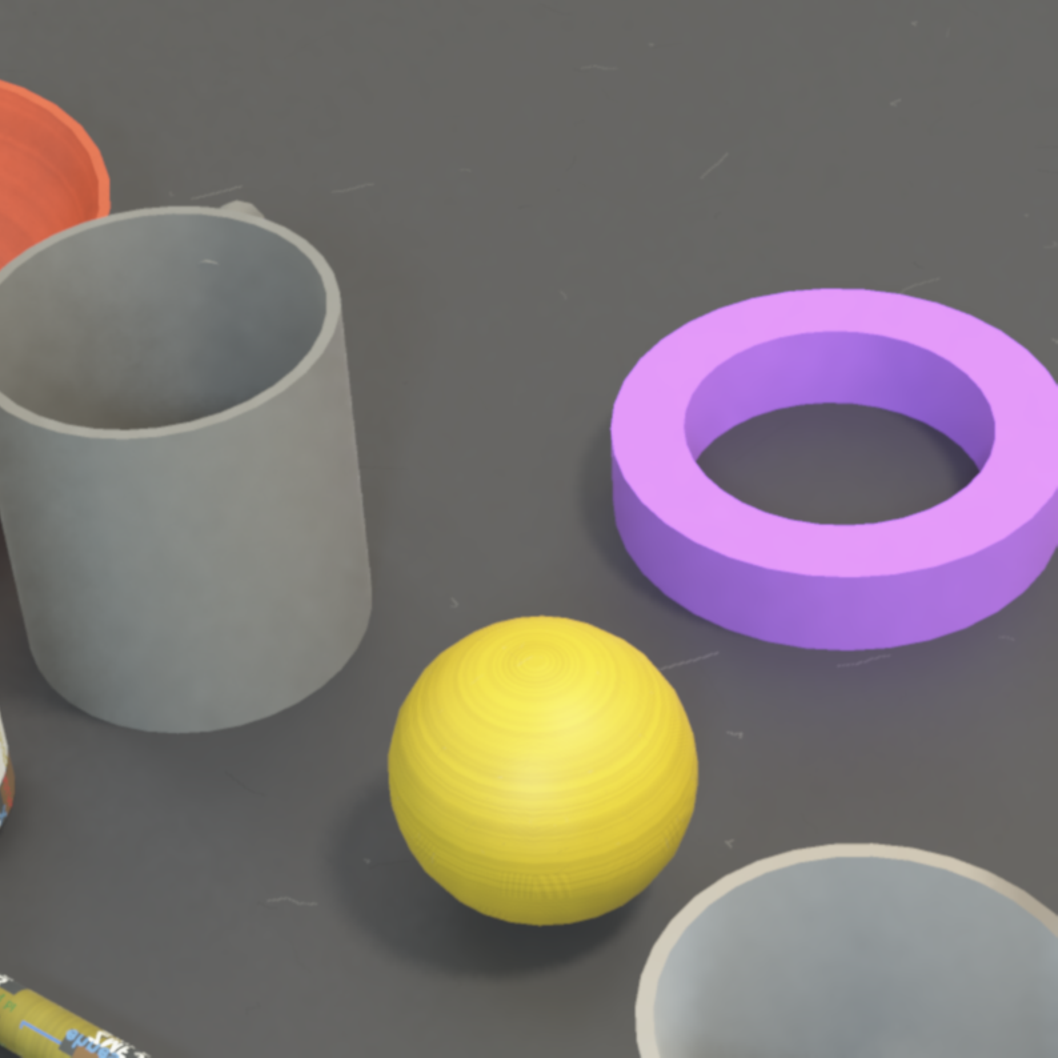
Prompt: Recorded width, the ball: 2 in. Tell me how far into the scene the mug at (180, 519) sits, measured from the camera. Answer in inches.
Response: 19.1 in

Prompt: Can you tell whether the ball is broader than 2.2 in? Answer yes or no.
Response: no

